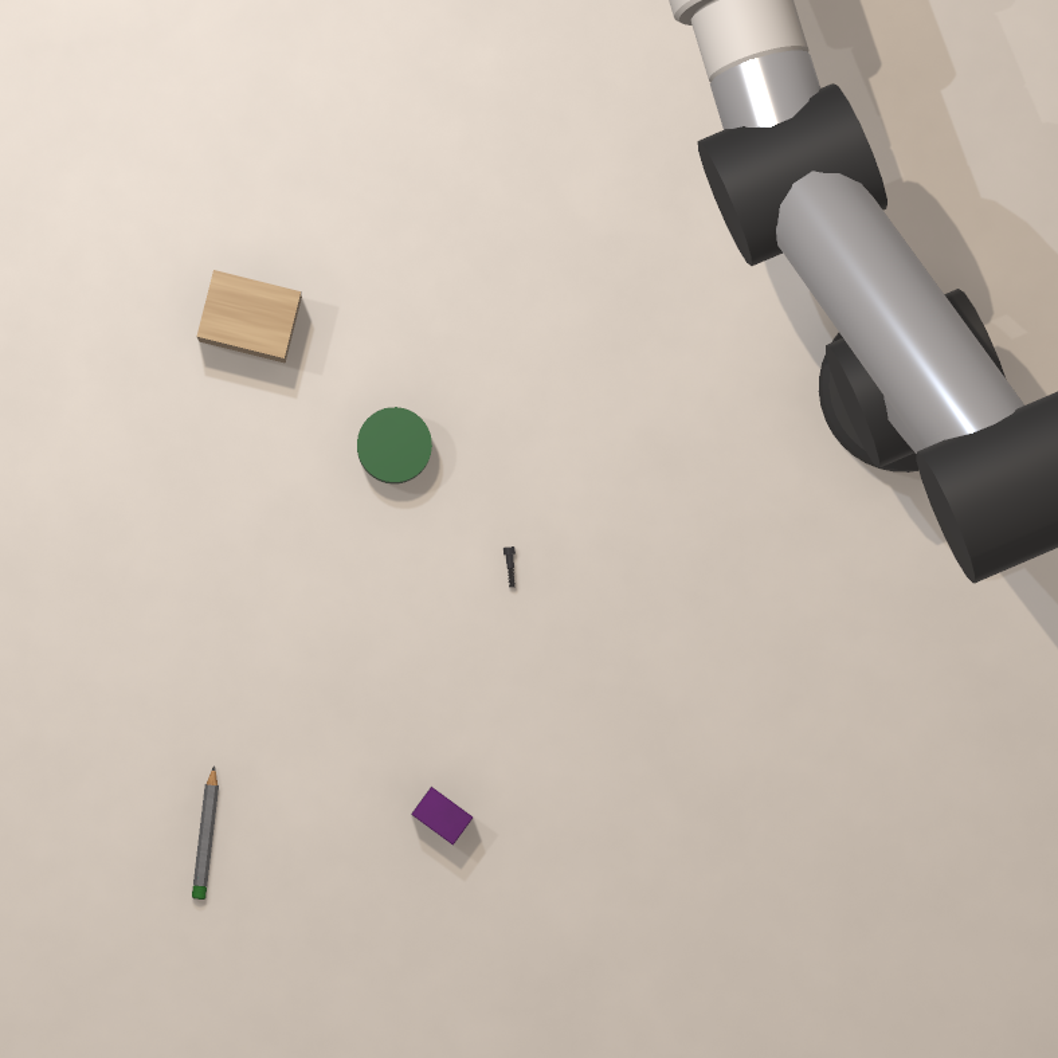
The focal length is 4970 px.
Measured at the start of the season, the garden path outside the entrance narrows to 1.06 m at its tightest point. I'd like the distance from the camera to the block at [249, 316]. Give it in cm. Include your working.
True span ≈ 5.9 cm
Edge pixels: (204, 305), (293, 327)
Span in the image = √((293 − 204)² + (327 − 305)²) = 92 px
Distance from the camera = focal length × true span ÷ span in the image = 4970 × 5.9 ÷ 92 = 318.7 cm
